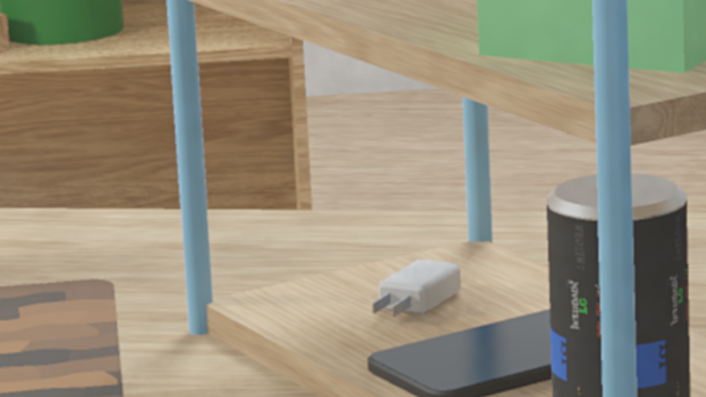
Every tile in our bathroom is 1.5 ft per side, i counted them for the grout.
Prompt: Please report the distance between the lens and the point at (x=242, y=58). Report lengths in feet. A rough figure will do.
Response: approximately 8 ft

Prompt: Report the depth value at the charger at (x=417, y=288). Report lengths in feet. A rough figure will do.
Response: approximately 5 ft

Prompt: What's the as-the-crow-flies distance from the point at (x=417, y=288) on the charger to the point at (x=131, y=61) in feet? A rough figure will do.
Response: approximately 3 ft

